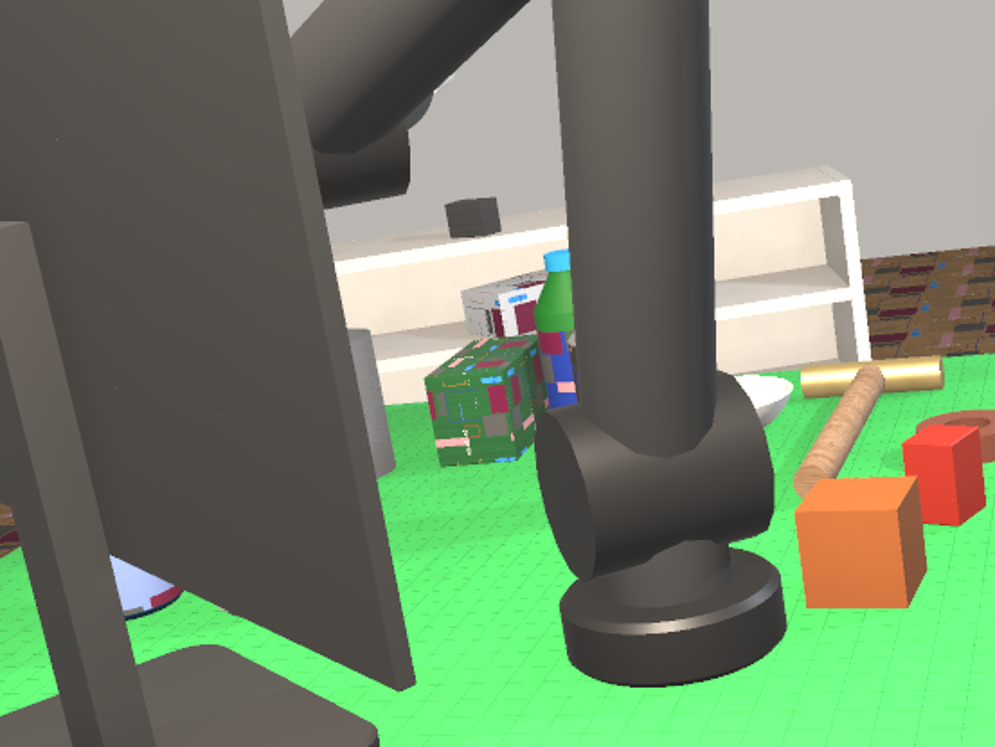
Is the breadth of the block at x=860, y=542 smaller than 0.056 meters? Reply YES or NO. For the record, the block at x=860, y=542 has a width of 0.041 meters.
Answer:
YES
